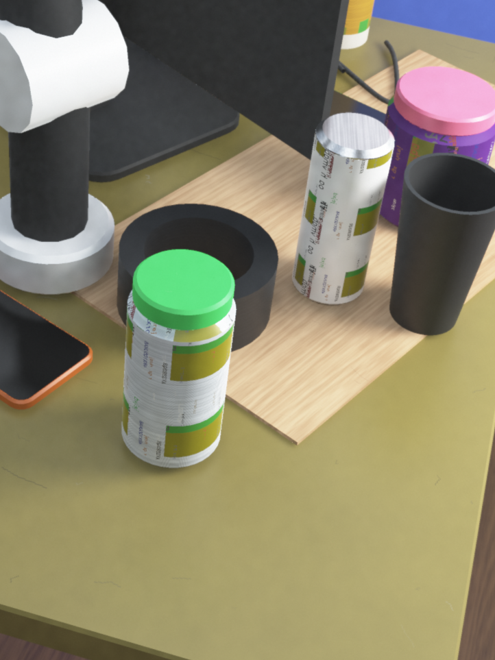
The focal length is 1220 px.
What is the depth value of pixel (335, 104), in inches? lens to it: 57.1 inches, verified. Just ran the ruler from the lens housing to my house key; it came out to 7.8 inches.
57.1 inches
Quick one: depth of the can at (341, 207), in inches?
approximately 43.5 inches
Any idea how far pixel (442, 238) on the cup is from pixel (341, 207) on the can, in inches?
approximately 3.8 inches
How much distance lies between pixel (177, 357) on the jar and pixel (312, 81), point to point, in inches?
approximately 13.8 inches
